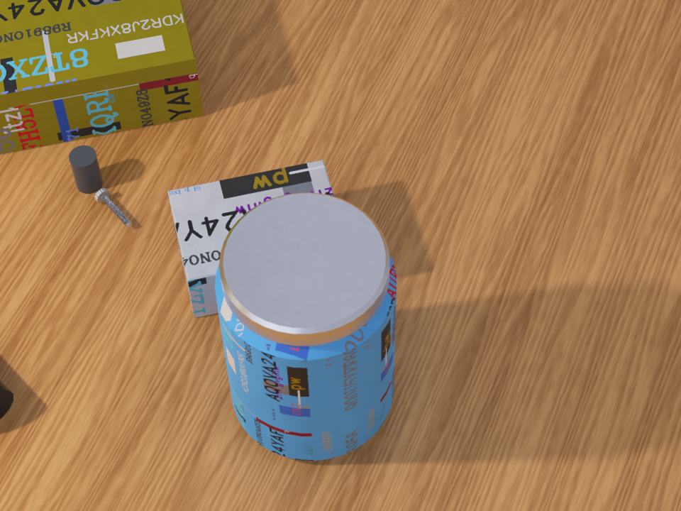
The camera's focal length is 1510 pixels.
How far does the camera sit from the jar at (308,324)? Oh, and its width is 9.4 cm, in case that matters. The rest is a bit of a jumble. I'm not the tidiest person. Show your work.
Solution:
True span ~ 9.4 cm (given)
Opposite edges: (220, 326), (395, 326)
Span in the image = 395 - 220 = 175 px
Distance = focal length * true span / span in the image = 1510 * 9.4 / 175 = 81.1 cm
